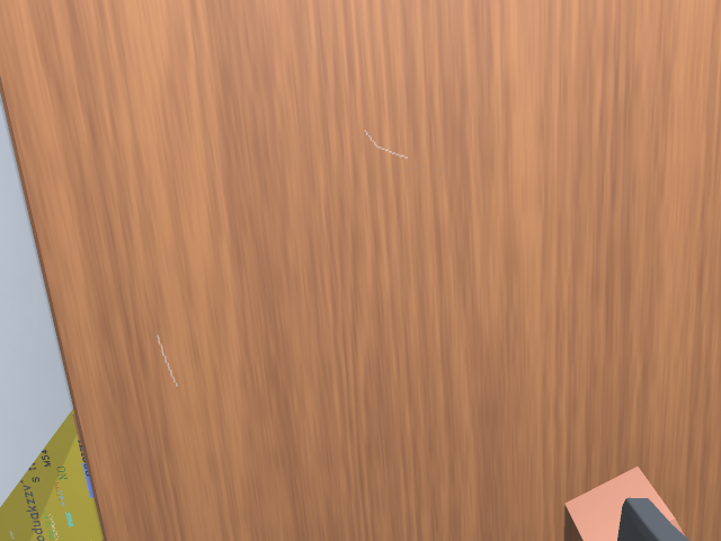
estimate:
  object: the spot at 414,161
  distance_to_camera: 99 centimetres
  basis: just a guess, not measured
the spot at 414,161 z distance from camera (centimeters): 20
